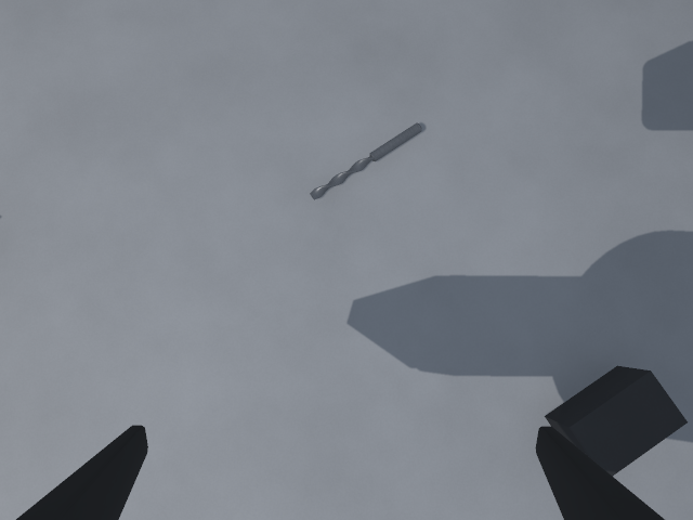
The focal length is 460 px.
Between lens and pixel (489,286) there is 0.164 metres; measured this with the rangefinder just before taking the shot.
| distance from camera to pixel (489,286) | 0.164 metres. |
